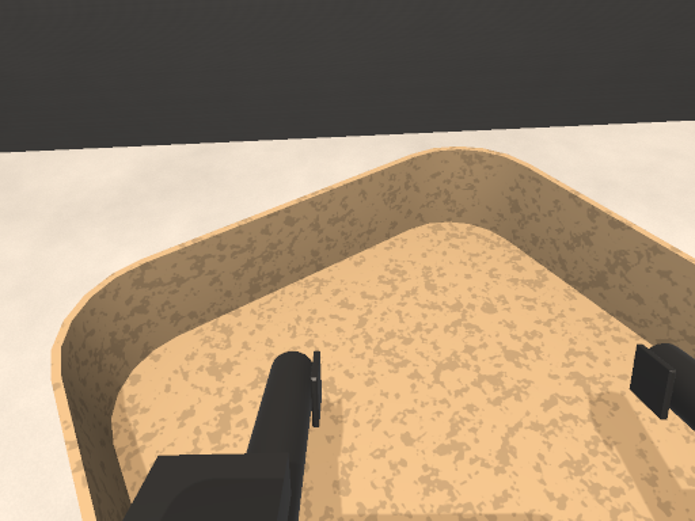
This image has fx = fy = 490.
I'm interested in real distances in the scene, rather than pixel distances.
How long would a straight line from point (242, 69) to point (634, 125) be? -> 44.3 centimeters.
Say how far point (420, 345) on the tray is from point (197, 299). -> 8.9 centimeters.
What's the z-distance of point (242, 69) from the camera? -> 59.6 centimeters.
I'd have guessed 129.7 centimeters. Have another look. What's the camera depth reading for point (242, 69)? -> 59.6 centimeters.
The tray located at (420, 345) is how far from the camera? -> 19.2 centimeters.
